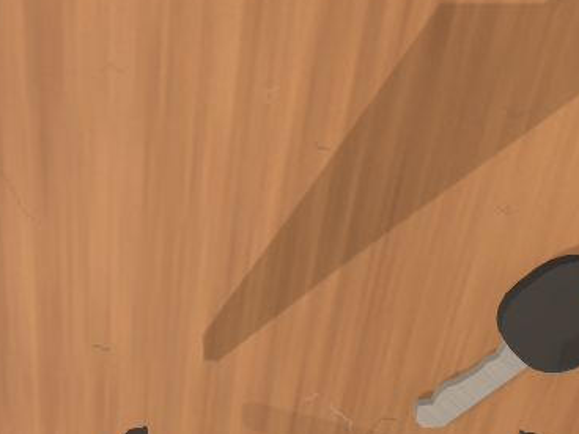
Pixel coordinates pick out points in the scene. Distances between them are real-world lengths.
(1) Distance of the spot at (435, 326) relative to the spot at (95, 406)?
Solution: Approx. 73 mm.
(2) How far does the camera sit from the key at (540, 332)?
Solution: Approx. 115 mm.
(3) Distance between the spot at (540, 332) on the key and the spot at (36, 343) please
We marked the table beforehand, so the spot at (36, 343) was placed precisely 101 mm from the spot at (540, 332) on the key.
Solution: 101 mm.
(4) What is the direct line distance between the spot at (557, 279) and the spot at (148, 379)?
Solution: Approx. 85 mm.
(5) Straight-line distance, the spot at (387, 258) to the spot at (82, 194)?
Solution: Approx. 57 mm.
